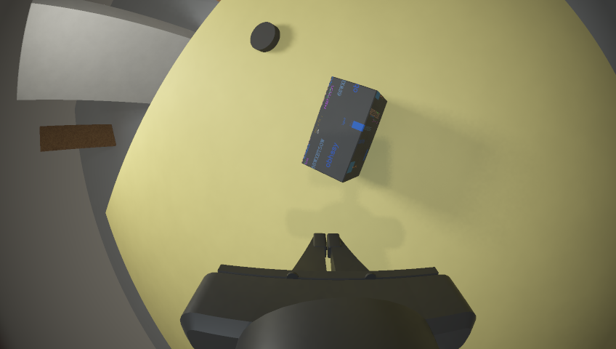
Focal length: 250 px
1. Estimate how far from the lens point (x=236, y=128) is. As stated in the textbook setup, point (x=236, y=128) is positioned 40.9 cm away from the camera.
40.9 cm.
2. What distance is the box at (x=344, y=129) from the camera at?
25.6 cm.
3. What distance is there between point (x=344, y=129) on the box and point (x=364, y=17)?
17.6 cm.
